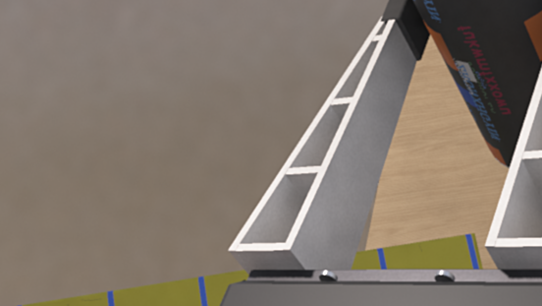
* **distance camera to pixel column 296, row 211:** 0.3 metres
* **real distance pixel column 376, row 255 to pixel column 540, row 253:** 0.37 metres
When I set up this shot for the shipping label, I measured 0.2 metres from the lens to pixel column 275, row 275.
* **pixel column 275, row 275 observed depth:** 0.2 metres
